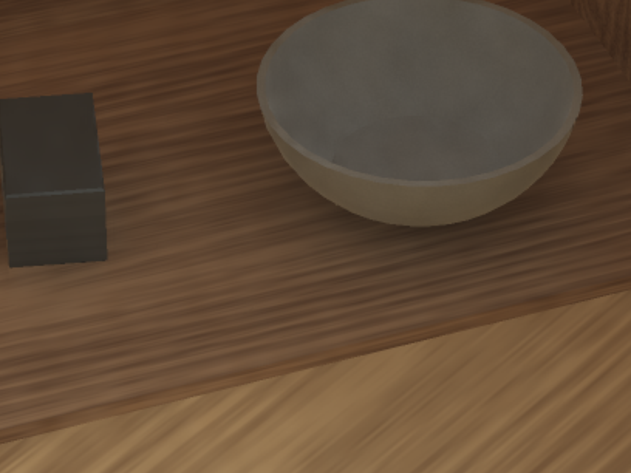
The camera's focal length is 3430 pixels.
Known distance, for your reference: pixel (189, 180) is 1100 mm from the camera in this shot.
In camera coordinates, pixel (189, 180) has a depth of 1100 mm.
